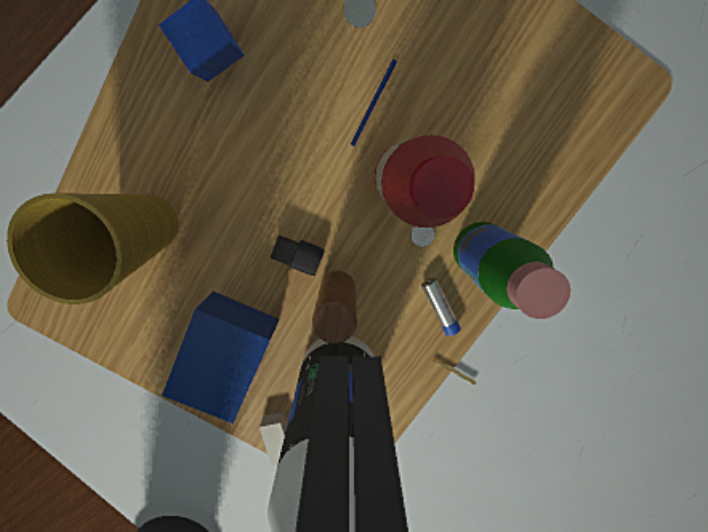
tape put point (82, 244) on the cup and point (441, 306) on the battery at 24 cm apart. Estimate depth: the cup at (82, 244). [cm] approximately 24 cm
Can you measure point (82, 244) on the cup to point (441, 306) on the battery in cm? 24 cm
